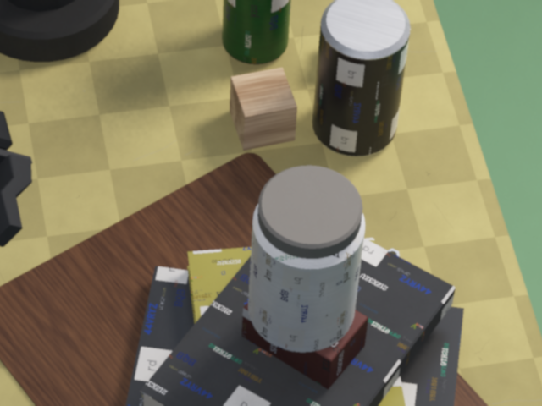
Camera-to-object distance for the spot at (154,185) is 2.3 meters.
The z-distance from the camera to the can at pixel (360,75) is 2.22 meters.
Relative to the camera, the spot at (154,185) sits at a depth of 2.3 meters.
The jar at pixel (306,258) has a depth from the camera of 1.9 meters.
